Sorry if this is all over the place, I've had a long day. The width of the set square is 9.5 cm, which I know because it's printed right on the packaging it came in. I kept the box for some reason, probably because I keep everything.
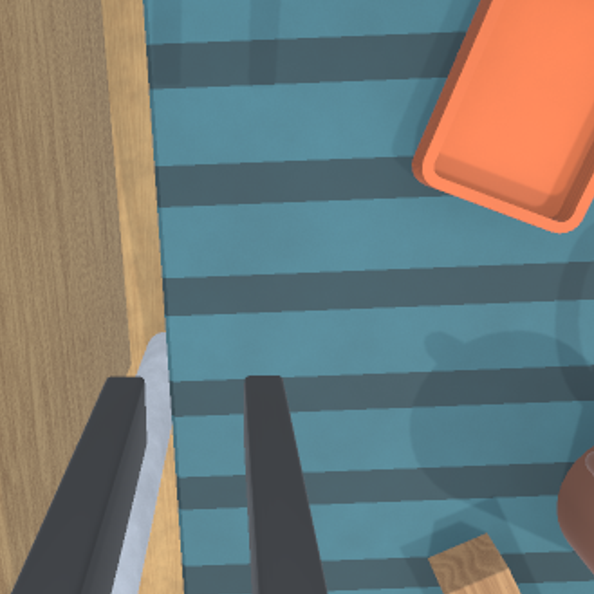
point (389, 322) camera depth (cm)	23.5
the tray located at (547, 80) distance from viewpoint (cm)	20.5
